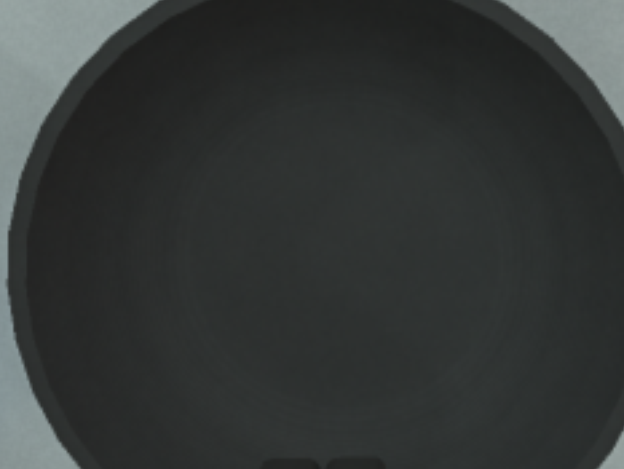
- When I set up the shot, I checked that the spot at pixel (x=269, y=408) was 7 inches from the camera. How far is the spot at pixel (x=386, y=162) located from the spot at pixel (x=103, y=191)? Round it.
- I get 2 inches.
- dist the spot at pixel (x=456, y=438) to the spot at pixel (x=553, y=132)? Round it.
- Straight line: 2 inches.
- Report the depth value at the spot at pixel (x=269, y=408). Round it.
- 7 inches from the camera.
